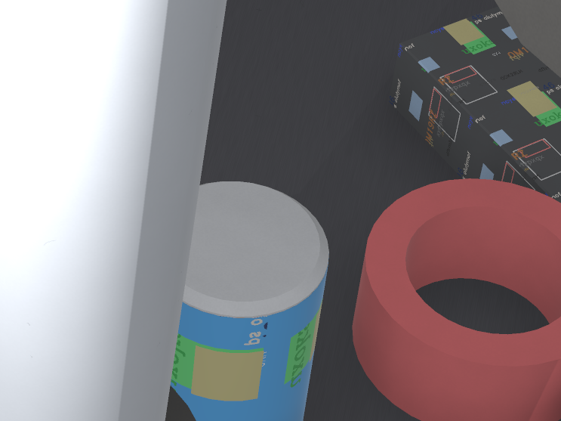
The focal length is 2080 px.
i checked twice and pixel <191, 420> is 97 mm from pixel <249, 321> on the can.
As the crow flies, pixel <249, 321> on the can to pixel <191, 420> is 97 mm.
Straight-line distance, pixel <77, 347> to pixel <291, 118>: 456 mm.
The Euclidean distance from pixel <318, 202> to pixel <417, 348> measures 137 mm.
